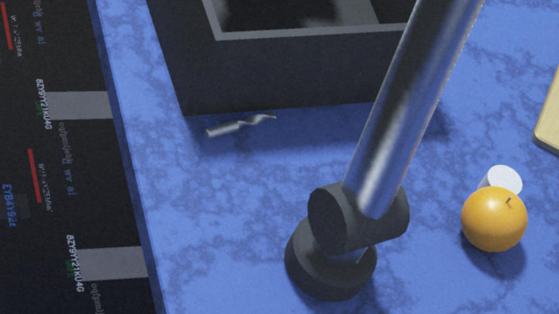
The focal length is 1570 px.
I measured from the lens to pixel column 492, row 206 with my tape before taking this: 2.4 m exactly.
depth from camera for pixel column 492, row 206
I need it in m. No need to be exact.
2.4 m
